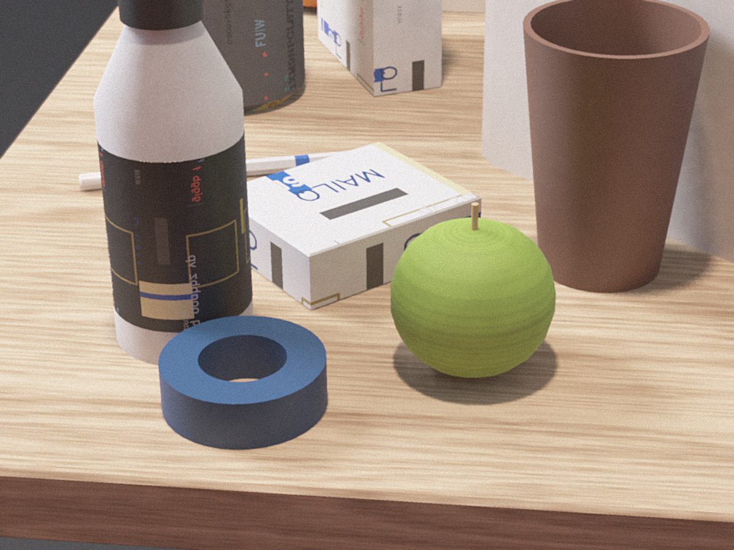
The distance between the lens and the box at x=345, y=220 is 64 cm.
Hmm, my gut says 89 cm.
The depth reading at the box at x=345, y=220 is 64 cm.
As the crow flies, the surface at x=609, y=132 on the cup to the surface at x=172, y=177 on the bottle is 17 cm.
